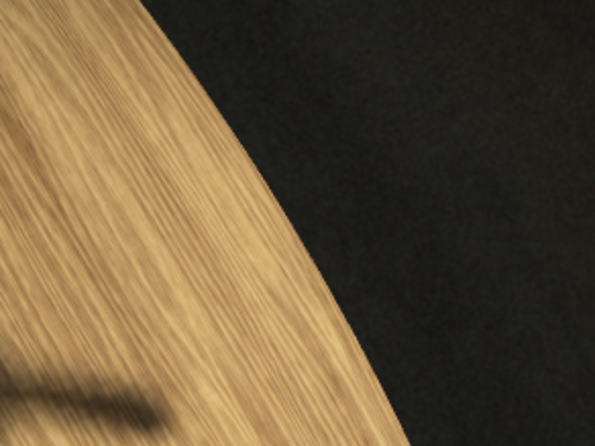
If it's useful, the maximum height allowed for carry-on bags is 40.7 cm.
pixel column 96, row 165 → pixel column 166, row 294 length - 7.5 cm
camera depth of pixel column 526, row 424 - 36 cm
